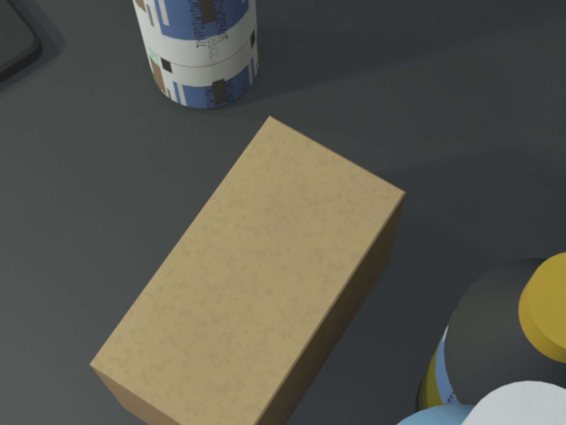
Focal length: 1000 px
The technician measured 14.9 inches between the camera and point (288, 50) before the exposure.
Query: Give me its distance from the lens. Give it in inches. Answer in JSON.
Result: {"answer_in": 14.9}
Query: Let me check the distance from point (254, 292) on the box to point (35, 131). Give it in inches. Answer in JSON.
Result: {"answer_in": 5.2}
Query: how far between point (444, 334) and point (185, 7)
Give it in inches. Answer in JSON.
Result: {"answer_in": 5}
